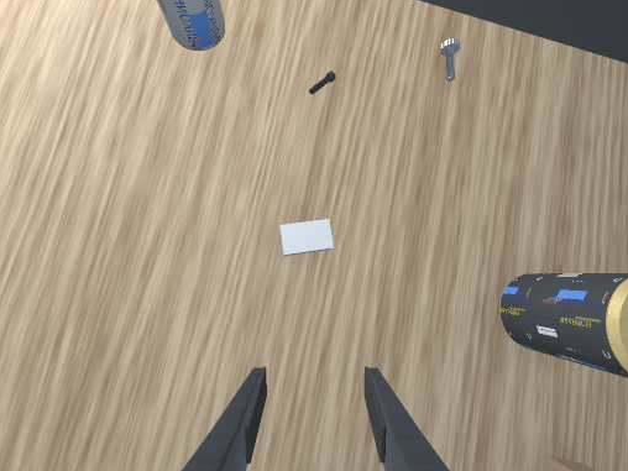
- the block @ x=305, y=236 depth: 27.4 cm
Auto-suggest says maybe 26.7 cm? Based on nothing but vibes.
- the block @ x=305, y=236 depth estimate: 27.4 cm
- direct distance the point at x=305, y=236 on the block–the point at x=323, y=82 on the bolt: 15.9 cm
